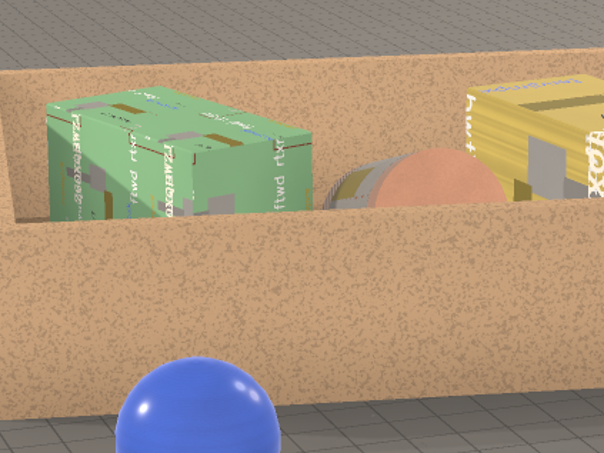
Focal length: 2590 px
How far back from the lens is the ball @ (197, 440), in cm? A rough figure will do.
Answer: Roughly 86 centimetres
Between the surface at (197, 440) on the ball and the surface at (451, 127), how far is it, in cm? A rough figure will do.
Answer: Roughly 46 centimetres
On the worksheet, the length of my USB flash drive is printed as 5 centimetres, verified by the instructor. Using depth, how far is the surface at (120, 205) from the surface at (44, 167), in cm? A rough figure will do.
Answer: Roughly 12 centimetres
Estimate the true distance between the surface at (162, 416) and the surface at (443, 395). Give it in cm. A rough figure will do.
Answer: Roughly 18 centimetres
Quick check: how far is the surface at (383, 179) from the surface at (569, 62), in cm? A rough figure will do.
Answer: Roughly 27 centimetres
